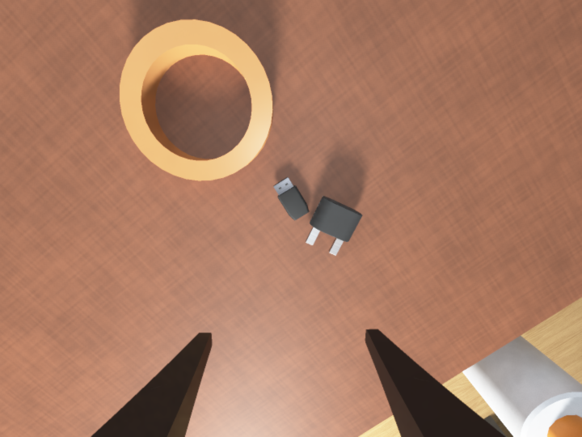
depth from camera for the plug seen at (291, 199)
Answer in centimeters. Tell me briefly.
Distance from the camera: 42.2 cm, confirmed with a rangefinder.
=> The camera is 42.2 cm from the plug seen at (291, 199).
